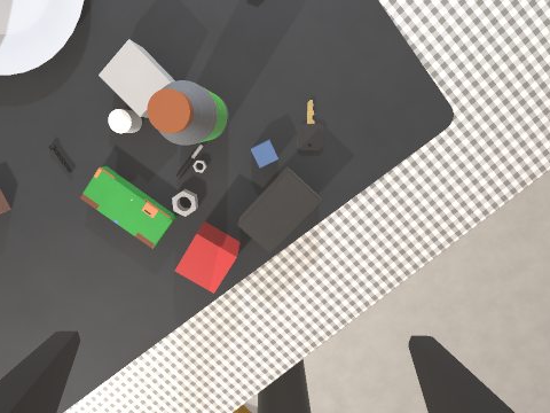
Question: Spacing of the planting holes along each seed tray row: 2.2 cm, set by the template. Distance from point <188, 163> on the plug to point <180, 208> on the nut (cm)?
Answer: 5.2 cm

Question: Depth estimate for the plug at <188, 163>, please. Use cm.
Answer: 38.6 cm

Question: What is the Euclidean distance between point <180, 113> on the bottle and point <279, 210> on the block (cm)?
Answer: 16.1 cm

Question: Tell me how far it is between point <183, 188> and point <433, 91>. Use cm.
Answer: 28.7 cm

